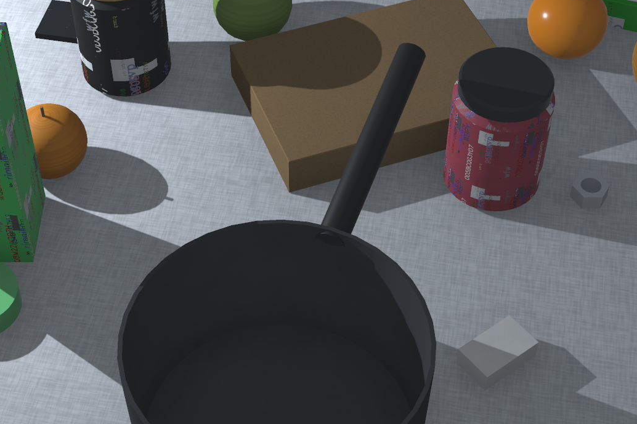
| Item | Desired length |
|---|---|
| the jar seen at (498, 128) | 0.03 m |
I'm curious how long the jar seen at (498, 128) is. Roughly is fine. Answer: about 0.13 m
